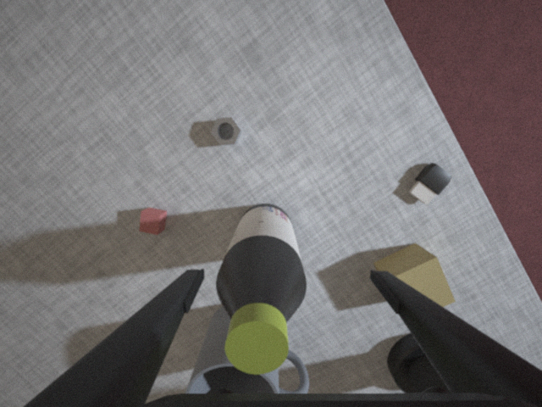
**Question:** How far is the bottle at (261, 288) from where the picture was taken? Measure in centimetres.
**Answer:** 12.9

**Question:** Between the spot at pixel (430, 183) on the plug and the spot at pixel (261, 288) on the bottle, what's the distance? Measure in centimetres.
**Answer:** 22.2

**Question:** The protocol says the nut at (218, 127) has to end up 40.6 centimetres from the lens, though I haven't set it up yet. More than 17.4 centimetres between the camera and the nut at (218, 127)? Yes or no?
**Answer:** yes

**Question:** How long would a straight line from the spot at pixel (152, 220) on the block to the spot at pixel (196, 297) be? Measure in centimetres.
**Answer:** 11.2

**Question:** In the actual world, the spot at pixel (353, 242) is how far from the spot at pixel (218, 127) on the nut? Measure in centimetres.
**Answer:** 19.7

